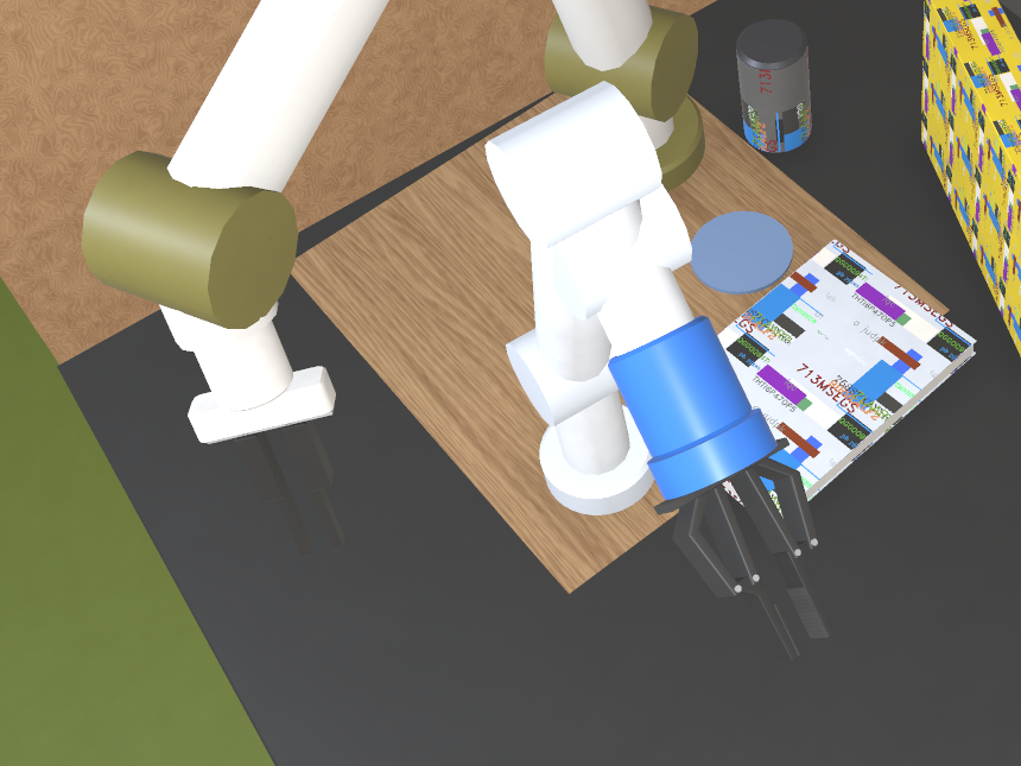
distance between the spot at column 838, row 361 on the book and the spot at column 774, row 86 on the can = 28 centimeters.
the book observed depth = 148 centimeters.
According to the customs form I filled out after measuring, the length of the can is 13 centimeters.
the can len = 13 centimeters.
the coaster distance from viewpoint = 158 centimeters.
